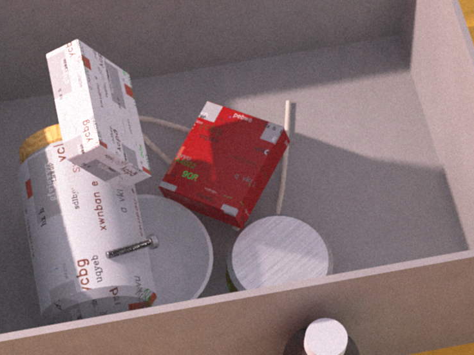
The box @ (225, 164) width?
0.08 metres
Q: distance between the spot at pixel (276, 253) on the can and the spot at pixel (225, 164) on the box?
0.08 metres
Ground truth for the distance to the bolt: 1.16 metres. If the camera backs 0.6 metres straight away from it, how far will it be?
1.76 metres
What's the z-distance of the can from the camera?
1.24 metres
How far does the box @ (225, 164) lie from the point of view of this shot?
1.25 metres
